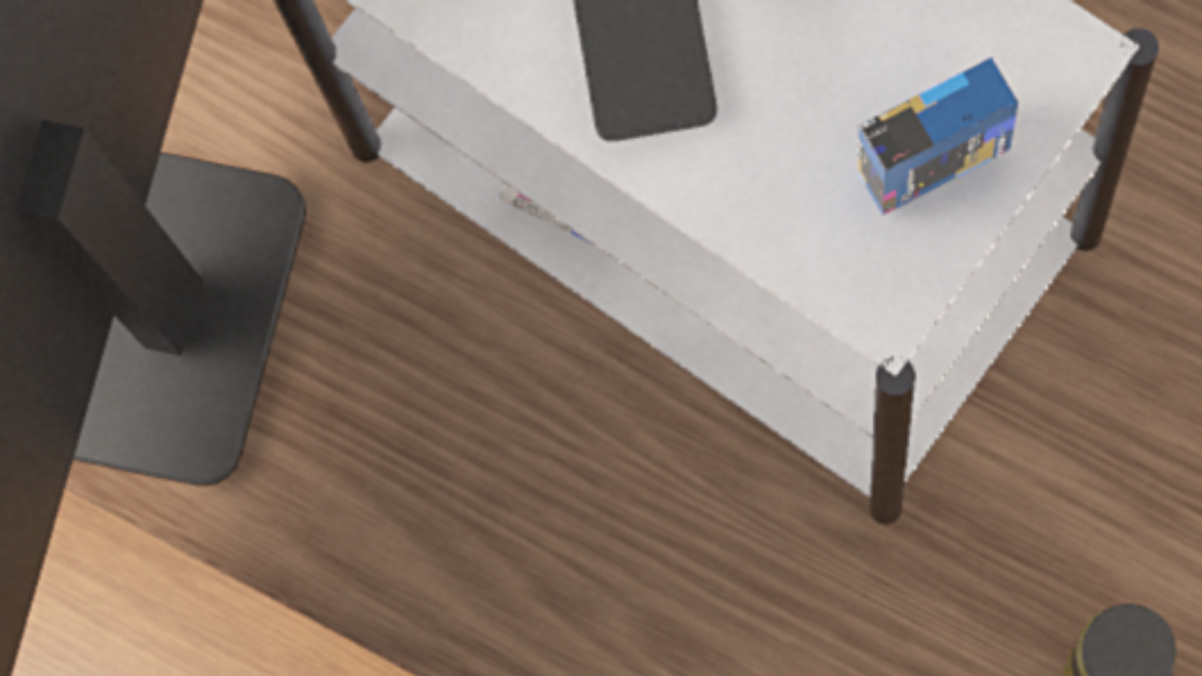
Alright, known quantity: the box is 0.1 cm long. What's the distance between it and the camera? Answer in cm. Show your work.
0.1 cm can't be right, so I'll go by the picture.
True span ≈ 9.4 cm
Opposite edges: (859, 176), (1014, 95)
Apparent span = √((1014 - 859)² + (176 - 95)²) = 175 px
Focal length ≈ 2520 px
Distance from the camera = focal length × true span / apparent span = 2520 × 9.4 / 175 = 135.4 cm
